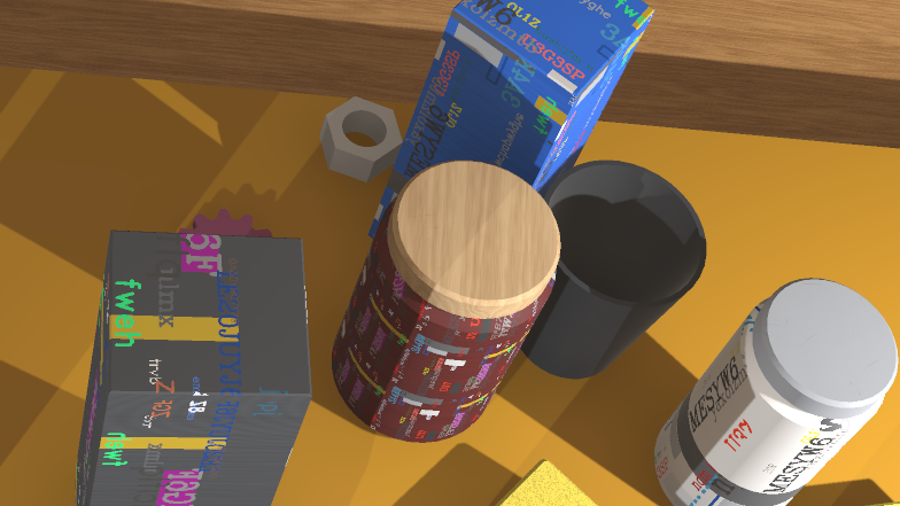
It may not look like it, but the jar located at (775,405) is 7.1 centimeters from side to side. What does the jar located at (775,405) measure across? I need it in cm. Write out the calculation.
True size = 7.1 cm (from the question)
So the width is 7.1 cm.
